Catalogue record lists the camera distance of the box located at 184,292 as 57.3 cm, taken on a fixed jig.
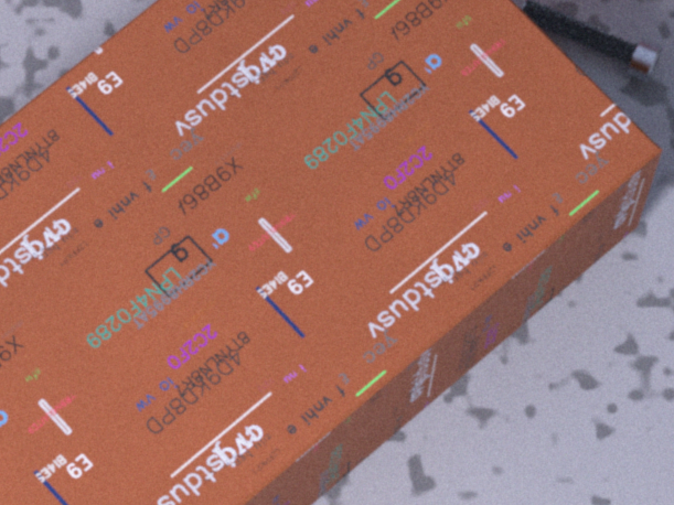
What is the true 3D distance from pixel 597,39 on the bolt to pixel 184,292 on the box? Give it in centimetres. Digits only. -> 10.4
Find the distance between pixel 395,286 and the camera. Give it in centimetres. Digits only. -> 57.5
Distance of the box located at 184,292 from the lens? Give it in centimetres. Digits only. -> 57.3
